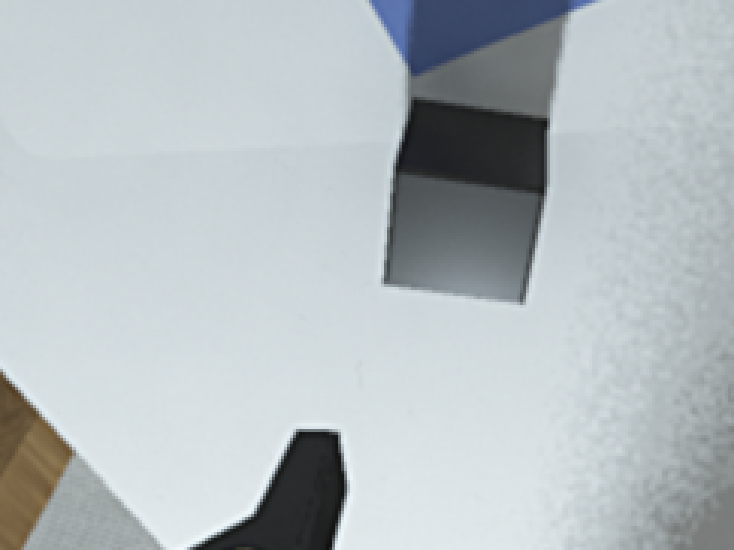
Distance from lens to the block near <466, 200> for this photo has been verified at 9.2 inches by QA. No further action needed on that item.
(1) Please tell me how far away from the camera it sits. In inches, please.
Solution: 9.2 inches
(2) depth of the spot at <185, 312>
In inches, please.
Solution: around 12.9 inches
